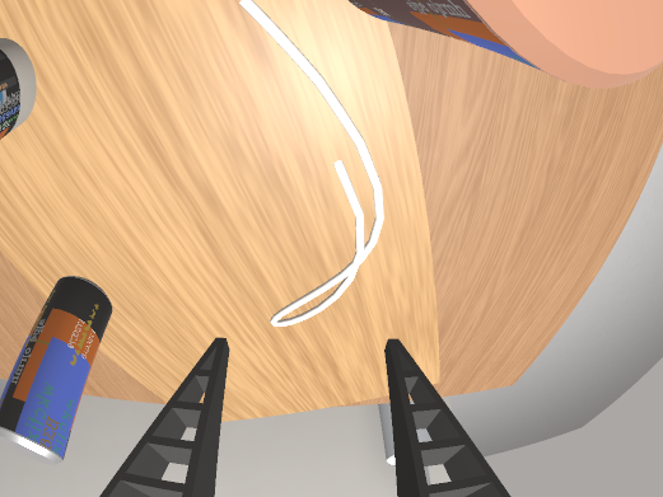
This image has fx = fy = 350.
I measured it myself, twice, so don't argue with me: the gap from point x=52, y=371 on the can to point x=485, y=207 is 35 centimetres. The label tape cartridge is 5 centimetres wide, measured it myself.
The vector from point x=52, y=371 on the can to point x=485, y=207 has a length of 35 centimetres.
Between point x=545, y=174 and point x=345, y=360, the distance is 27 centimetres.
